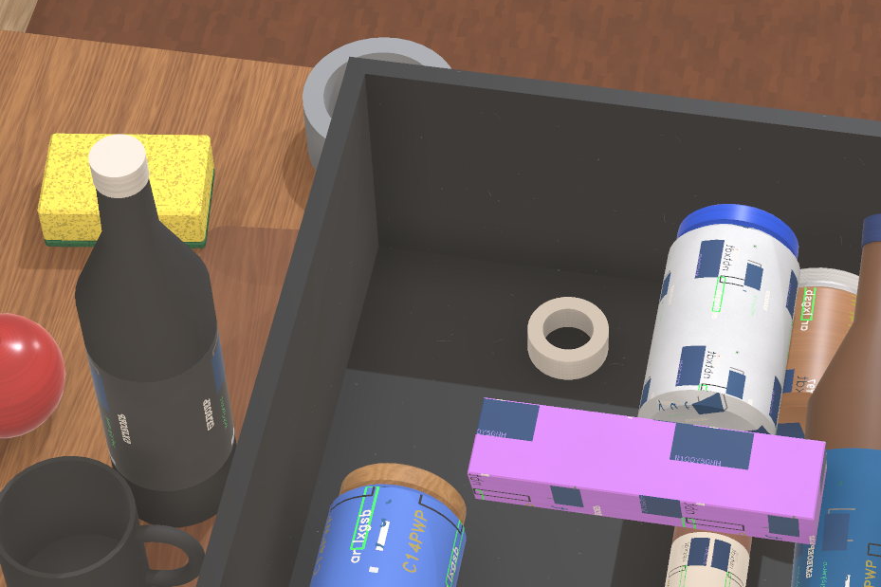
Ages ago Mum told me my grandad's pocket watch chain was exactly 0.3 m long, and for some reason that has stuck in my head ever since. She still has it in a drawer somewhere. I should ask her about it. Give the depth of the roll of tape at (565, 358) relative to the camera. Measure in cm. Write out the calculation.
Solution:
Physical size ≈ 5.0 cm
Opposite edges: (528, 338), (608, 338)
Size in pixels = 608 - 528 = 80 px
Focal length ≈ 2690 px
Depth = focal length · physical size / size in pixels = 2690 · 5.0 / 80 = 168.1 cm
